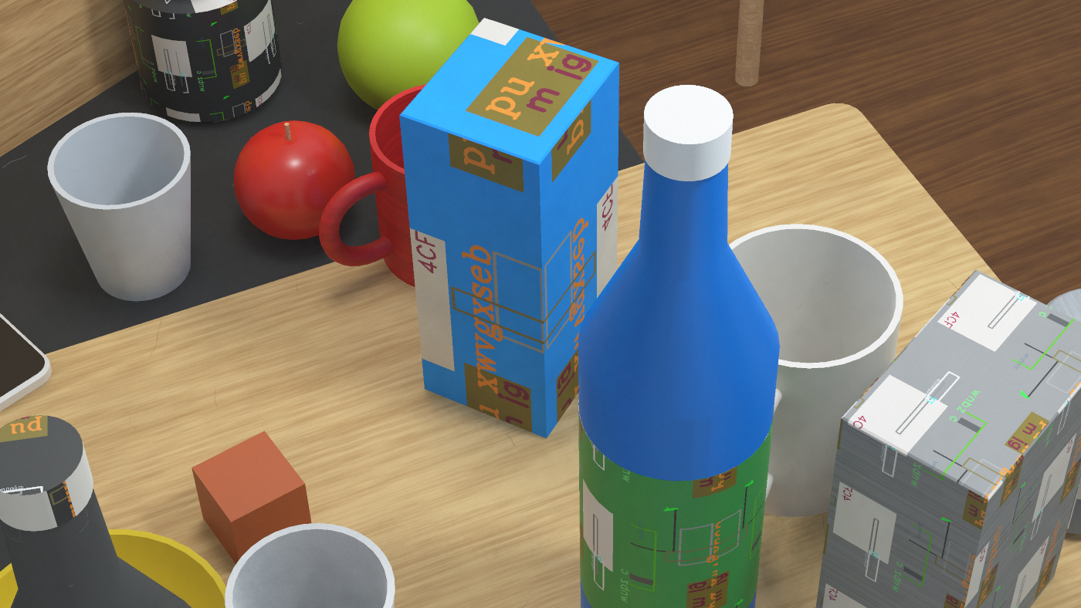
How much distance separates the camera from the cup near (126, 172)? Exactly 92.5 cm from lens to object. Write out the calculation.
Depth ≈ 92.5 cm (as stated)
There's nothing to calculate: the depth is 92.5 cm.
